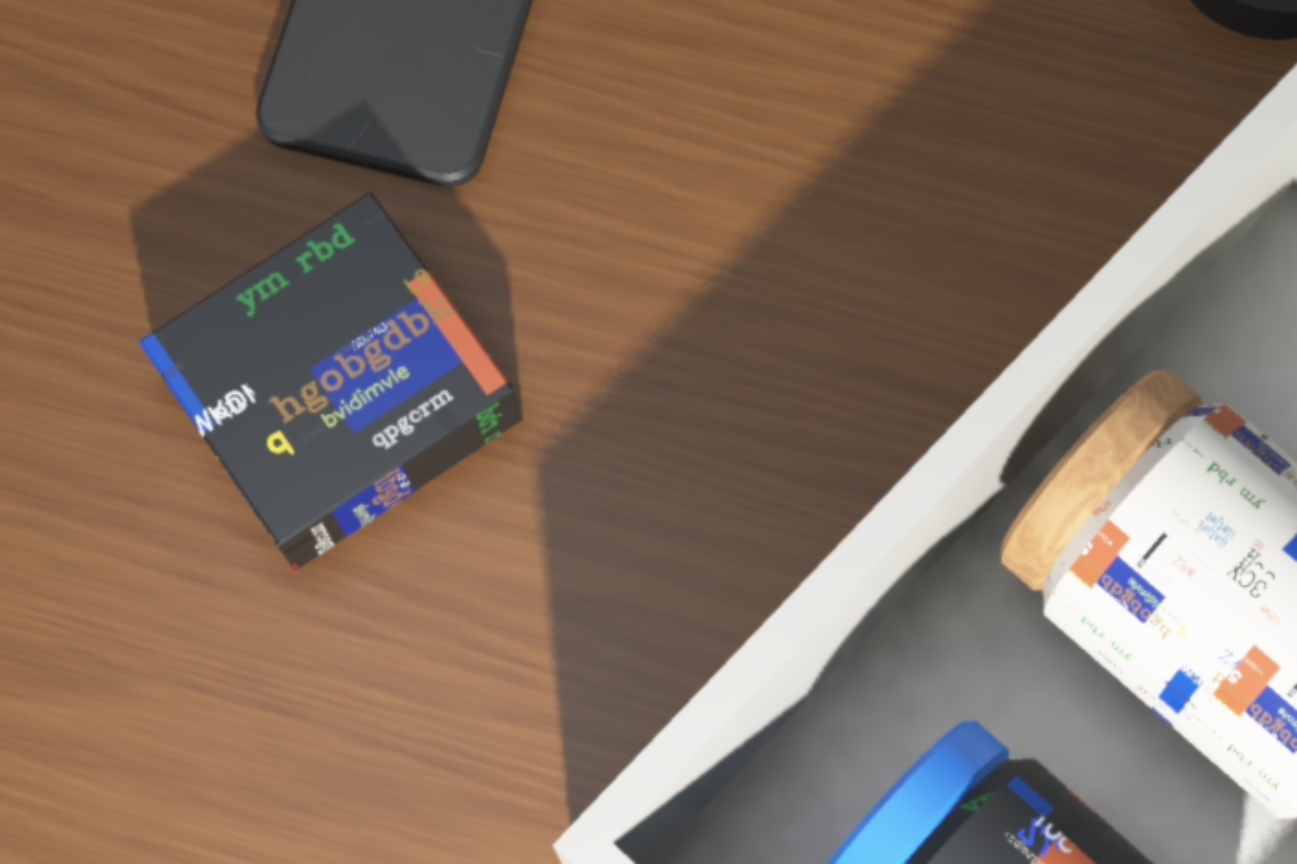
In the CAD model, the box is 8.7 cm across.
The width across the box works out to 8.7 cm.
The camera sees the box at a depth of 92.5 cm.
